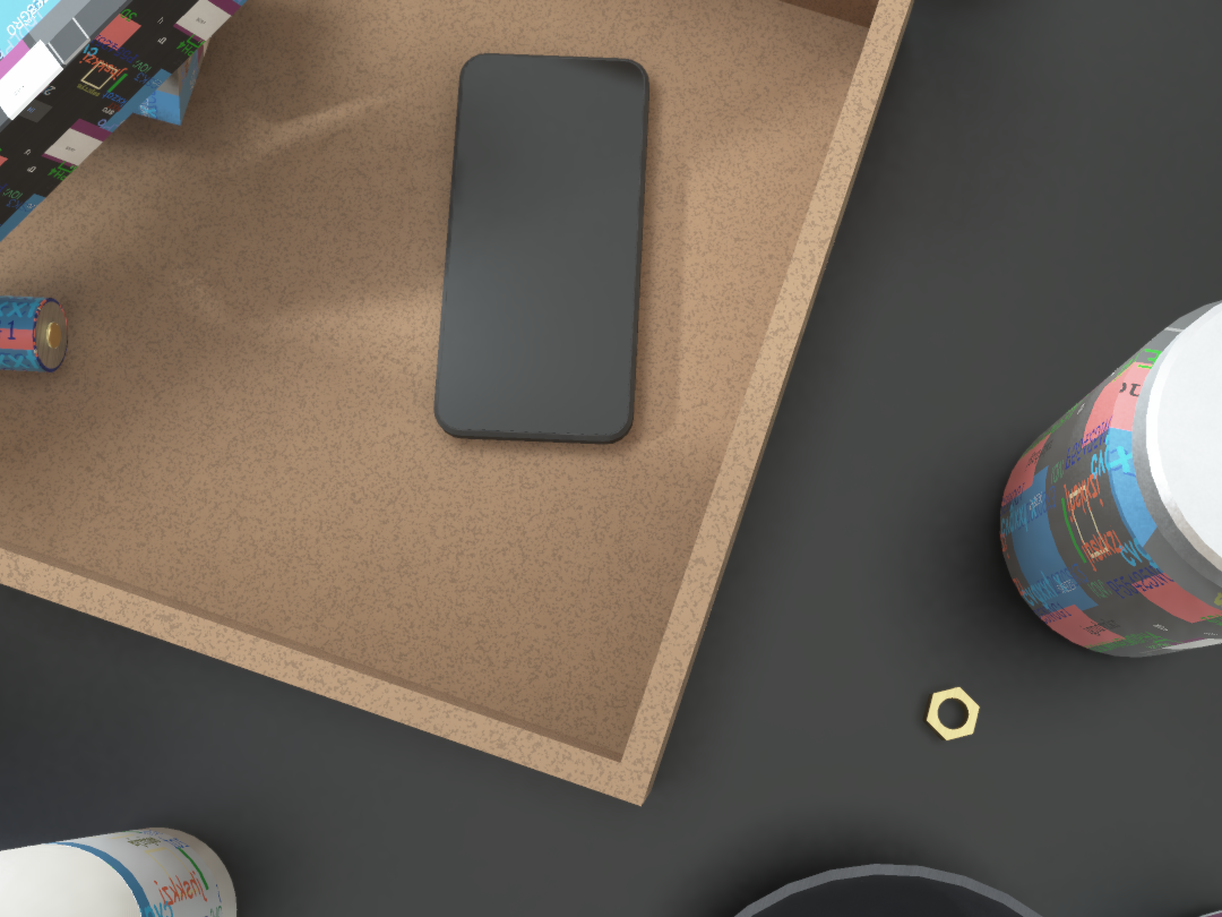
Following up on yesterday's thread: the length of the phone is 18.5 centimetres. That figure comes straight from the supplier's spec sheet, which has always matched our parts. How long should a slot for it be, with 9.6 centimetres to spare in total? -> 28.1 centimetres
